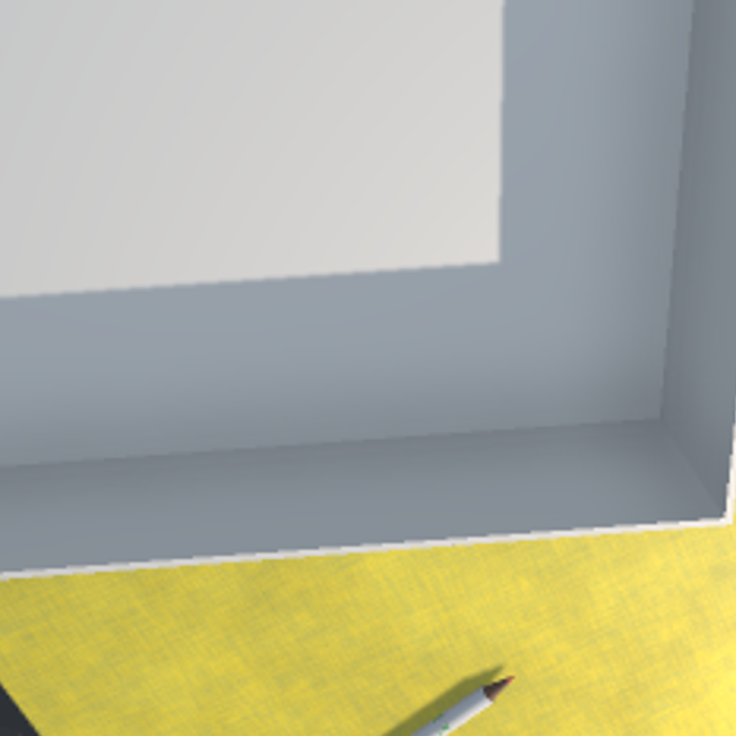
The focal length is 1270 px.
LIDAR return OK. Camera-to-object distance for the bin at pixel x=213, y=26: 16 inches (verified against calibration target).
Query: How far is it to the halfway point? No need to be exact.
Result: That would be 8 inches.
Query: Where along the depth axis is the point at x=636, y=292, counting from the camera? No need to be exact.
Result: That's 18 inches.
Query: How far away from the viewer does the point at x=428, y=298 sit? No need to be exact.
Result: It's 18 inches away.
